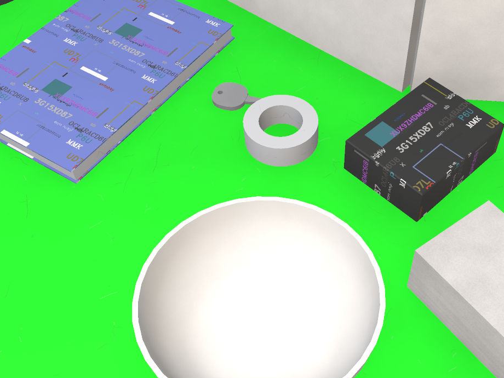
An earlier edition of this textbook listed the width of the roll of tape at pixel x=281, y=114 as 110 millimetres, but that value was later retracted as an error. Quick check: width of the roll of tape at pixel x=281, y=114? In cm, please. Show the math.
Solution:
Distance from the camera ≈ 48.2 cm
Edge pixels: (244, 130), (318, 130)
Apparent size = 318 − 244 = 74 px
Focal length ≈ 670 px
Physical size = distance from the camera × apparent size / focal length = 48.2 × 74 / 670 = 5.3 cm
